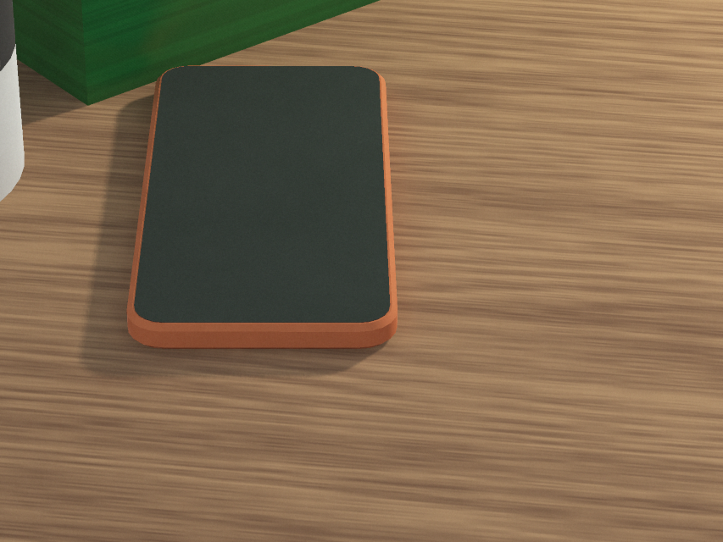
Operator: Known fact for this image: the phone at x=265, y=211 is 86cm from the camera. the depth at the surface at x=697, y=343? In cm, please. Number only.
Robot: 80.8
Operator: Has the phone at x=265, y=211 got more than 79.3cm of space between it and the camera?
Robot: Yes.
